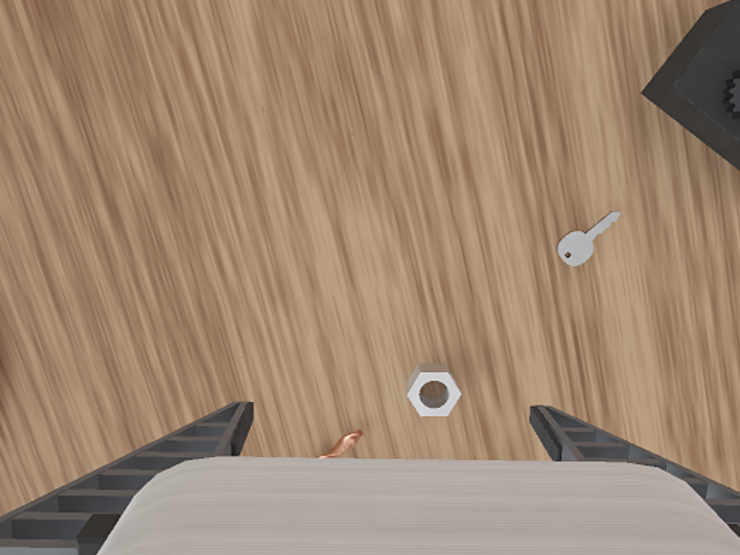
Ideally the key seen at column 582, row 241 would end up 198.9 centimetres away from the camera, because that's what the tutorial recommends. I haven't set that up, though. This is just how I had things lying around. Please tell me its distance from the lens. 38.7 centimetres.
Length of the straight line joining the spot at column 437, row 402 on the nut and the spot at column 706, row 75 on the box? 26 centimetres.
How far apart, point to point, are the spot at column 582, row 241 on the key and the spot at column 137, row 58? 31.3 centimetres.
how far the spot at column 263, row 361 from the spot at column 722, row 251 32.1 centimetres.
